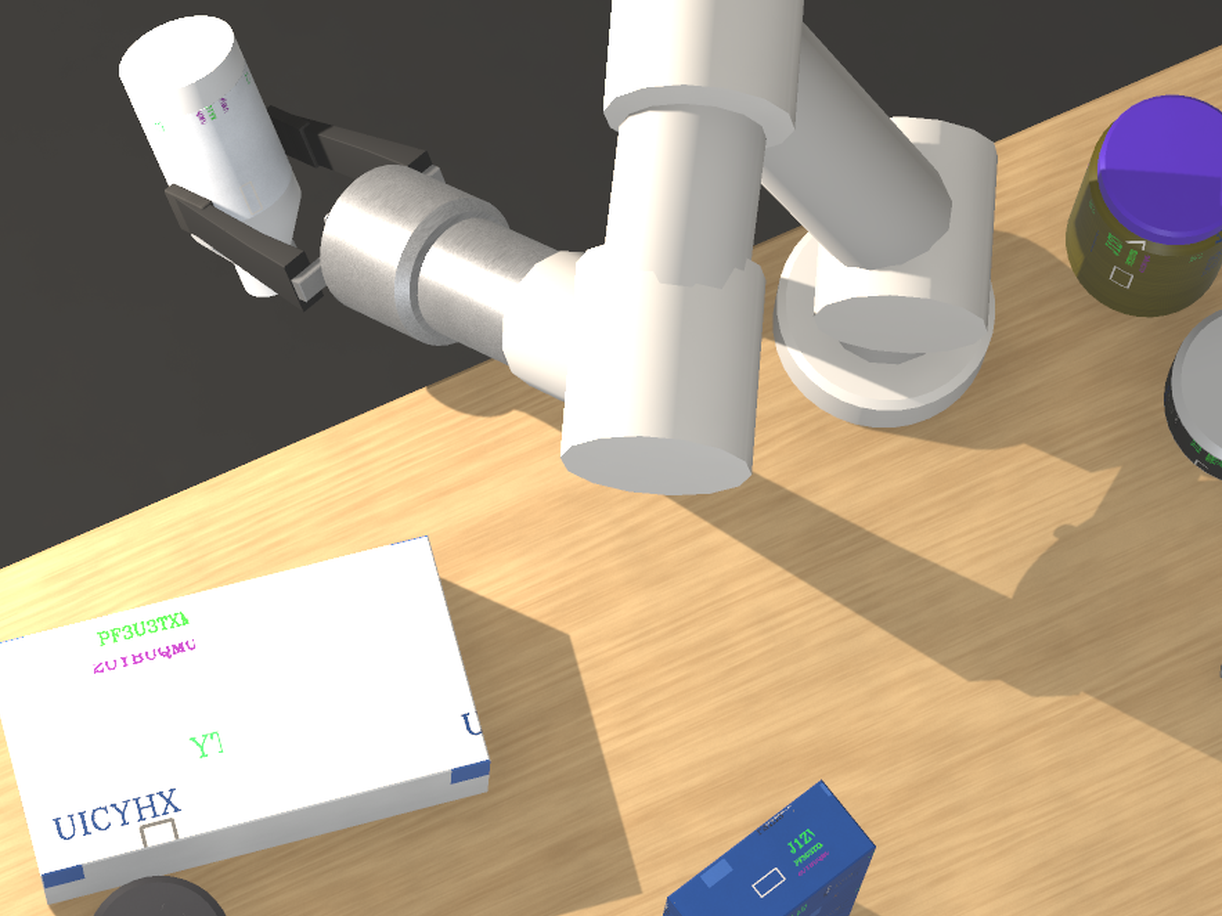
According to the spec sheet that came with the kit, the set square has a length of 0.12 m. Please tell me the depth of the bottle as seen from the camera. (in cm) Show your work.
Actual size ~ 10.1 cm
Edges: (163, 24), (252, 227)
Size in pixels = sqrt((252 - 163)**2 + (227 - 24)**2) = 222 px
Focal length ~ 5460 px
Depth = focal length * actual size / size in pixels = 5460 * 10.1 / 222 = 248.4 cm
